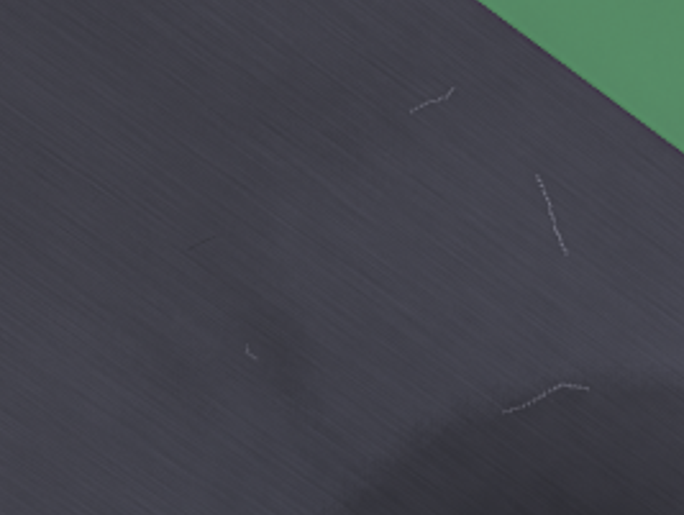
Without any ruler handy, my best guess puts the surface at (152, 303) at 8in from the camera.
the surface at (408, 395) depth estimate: 8in.
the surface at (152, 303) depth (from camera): 9in.
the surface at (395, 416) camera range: 8in.
